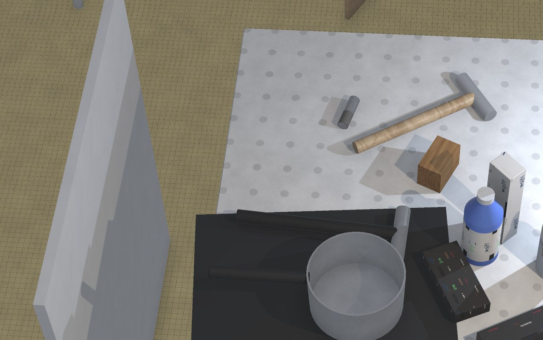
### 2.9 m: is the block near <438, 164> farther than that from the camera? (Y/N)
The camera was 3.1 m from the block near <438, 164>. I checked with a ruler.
Y

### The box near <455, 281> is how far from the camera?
3 m

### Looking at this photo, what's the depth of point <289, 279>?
2.9 m

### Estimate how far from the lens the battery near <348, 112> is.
3.3 m

